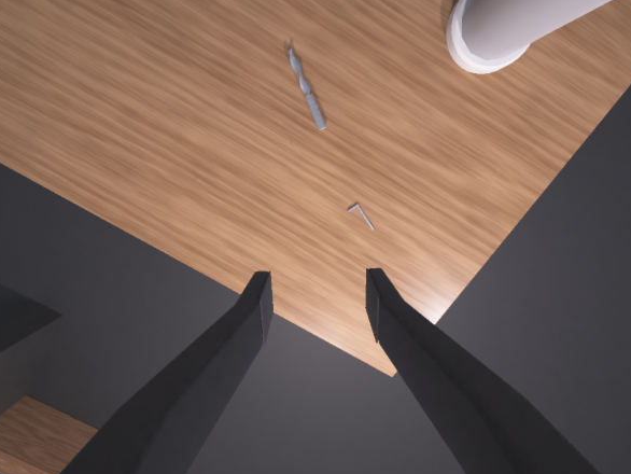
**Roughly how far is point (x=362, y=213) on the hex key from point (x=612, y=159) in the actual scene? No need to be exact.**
~119 centimeters

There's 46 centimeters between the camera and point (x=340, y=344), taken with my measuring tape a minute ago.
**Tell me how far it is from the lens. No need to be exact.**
46 centimeters

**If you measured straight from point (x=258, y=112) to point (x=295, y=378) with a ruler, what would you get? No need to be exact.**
~129 centimeters

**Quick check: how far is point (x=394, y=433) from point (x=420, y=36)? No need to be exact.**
~161 centimeters

